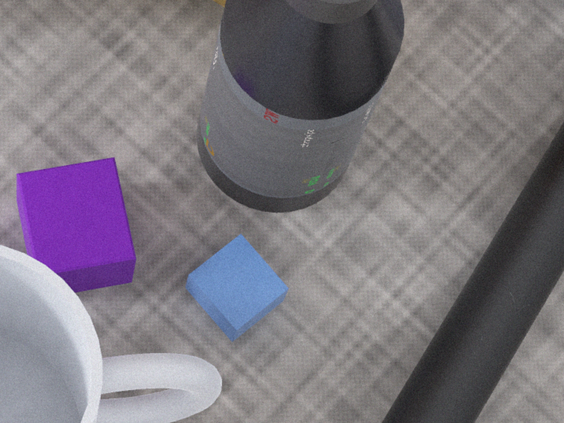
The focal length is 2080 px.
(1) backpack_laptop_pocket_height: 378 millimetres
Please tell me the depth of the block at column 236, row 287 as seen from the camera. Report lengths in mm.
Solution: 659
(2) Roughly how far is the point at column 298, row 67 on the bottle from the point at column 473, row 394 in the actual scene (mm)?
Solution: 128
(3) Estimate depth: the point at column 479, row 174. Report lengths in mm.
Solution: 697
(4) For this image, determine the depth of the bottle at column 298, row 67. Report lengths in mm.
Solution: 584
